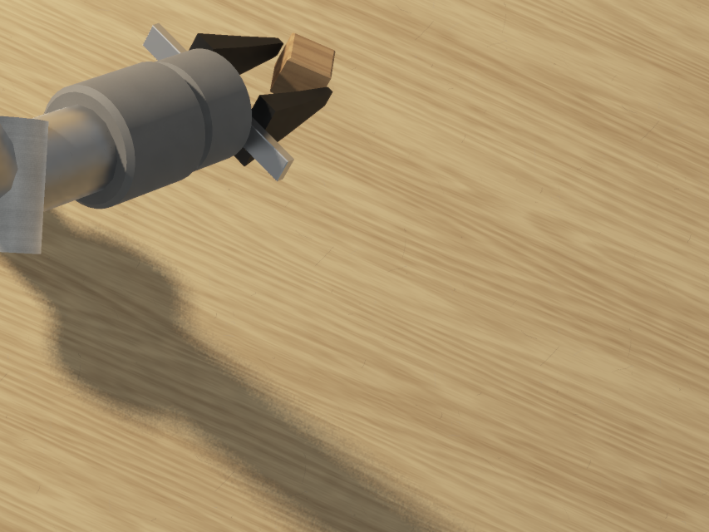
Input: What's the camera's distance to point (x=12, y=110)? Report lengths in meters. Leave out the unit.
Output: 1.75
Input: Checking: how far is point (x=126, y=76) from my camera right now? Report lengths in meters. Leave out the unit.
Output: 1.31
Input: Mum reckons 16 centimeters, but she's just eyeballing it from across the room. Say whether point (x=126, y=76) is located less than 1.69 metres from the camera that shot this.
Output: Yes
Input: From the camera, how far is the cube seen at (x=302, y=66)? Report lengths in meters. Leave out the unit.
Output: 1.41
